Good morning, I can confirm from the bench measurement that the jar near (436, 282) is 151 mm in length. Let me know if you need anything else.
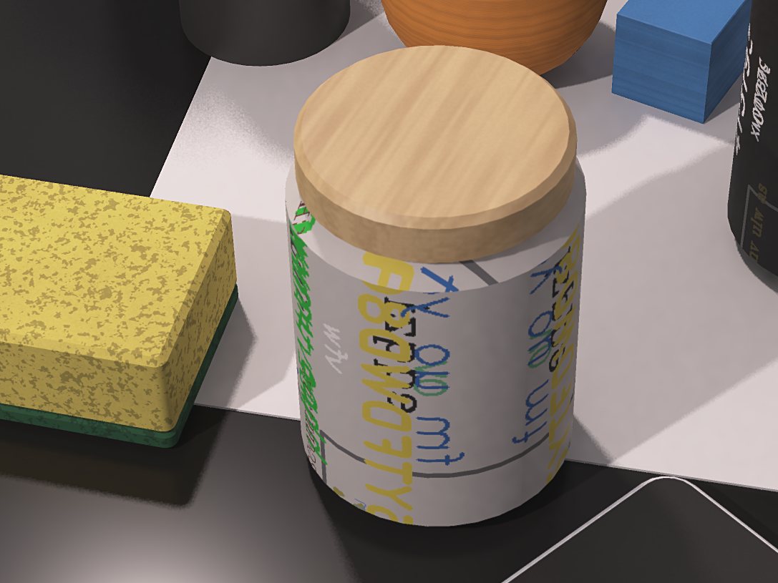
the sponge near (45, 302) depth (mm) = 718
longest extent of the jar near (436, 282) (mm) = 151
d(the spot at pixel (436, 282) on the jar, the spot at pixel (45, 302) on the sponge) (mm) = 160
